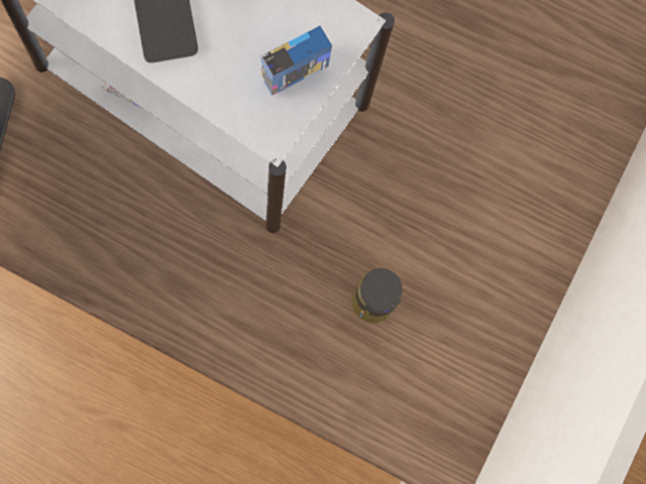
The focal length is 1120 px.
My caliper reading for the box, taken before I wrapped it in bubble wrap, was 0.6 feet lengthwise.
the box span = 0.6 feet
